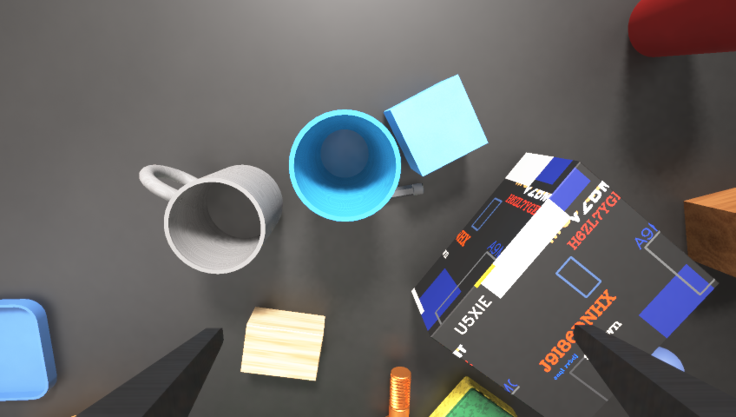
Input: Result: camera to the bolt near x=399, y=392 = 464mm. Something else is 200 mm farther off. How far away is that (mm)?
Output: It works out to 664 mm.
